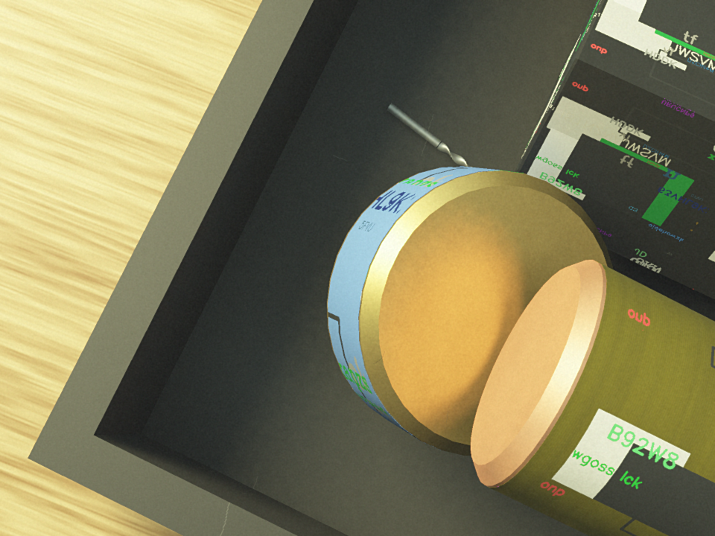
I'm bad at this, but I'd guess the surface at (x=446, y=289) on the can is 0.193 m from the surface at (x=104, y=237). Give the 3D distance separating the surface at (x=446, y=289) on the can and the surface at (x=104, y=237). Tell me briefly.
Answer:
Straight line: 0.143 m.
